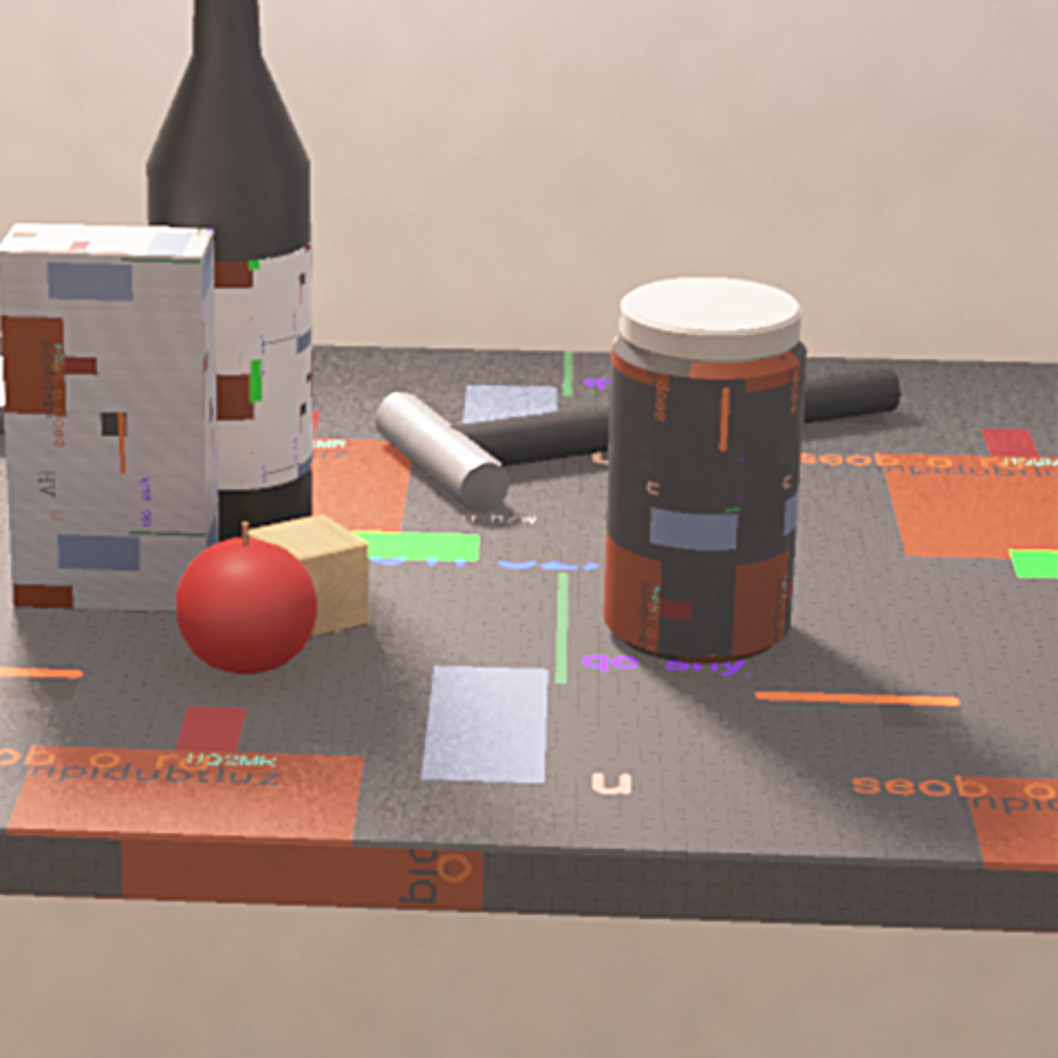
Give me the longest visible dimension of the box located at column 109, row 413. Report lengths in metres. 0.17 m
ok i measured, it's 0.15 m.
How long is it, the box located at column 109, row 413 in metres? 0.15 m
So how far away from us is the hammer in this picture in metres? 1.34 m
